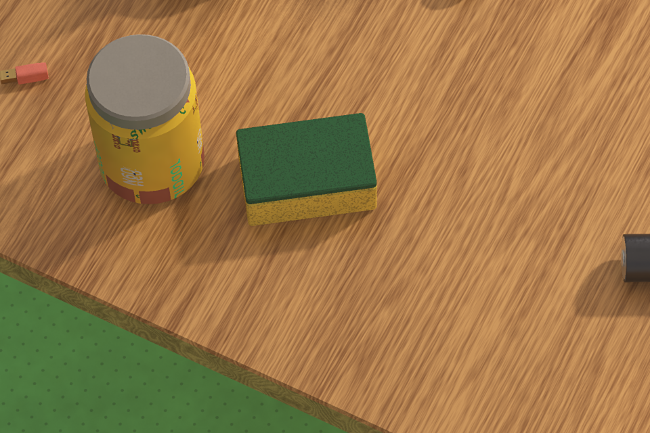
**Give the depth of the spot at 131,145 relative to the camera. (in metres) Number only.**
1.57

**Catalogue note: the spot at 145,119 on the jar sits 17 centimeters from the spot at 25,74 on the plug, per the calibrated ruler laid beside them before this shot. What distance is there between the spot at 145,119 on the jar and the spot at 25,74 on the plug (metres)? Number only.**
0.17

